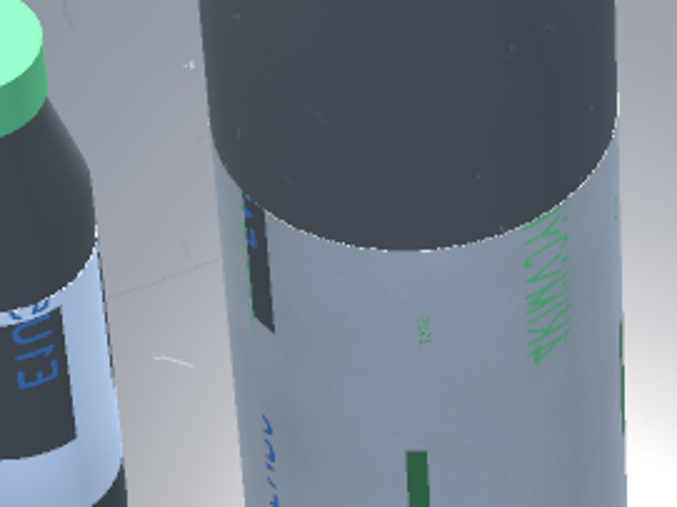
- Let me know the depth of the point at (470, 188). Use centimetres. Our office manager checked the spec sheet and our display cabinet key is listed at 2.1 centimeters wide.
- About 102.5 centimeters.
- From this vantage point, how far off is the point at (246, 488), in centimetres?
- About 112.2 centimeters.
